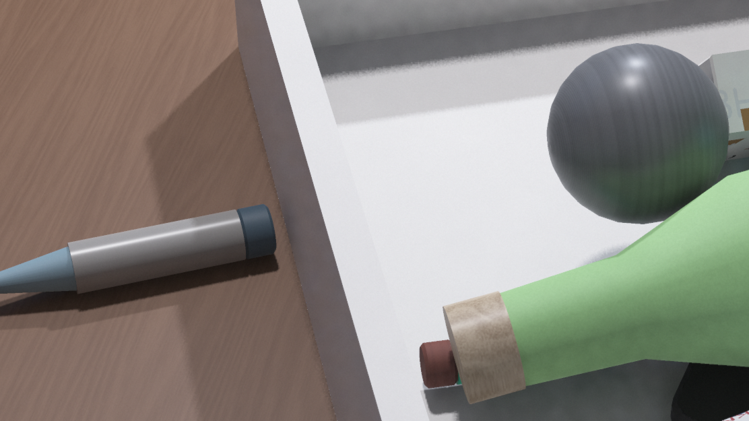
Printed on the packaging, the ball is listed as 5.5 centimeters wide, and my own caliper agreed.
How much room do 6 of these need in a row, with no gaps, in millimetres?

330 mm.

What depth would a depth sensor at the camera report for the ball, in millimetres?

585 mm.

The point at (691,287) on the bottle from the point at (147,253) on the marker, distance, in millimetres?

182 mm.

